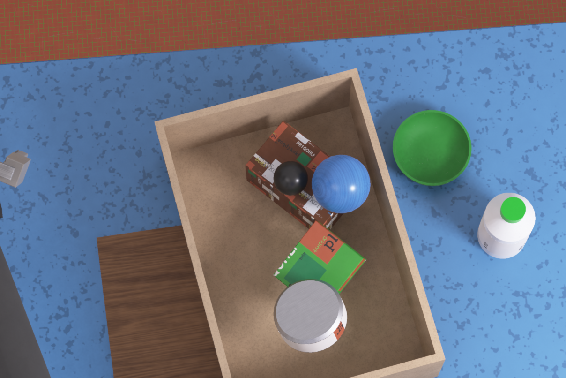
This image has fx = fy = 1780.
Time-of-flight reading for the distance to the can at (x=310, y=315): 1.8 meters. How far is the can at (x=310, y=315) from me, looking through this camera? 1.8 meters
